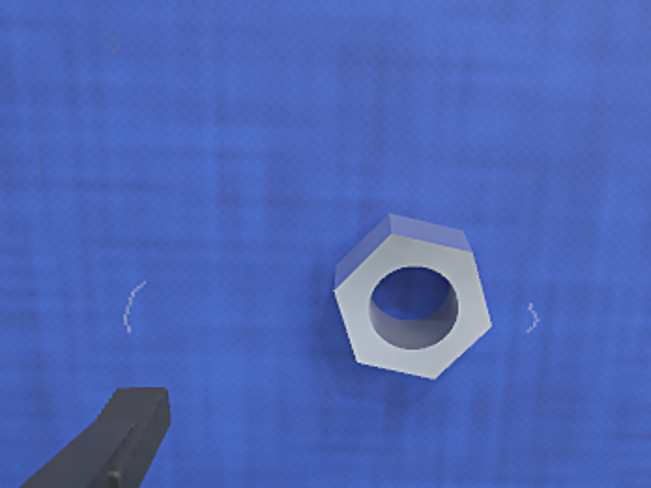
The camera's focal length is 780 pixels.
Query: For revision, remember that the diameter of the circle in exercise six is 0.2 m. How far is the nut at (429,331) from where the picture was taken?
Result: That's 0.185 m.
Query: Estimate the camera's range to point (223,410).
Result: I'd say 0.204 m.
